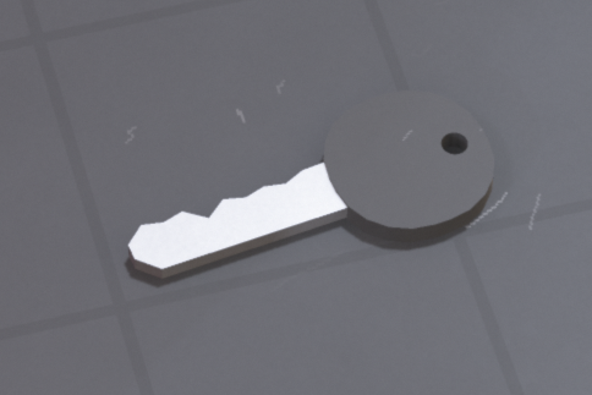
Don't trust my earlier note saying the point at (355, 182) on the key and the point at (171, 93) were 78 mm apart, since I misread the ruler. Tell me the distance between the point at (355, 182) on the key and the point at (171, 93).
That's roughly 33 mm.
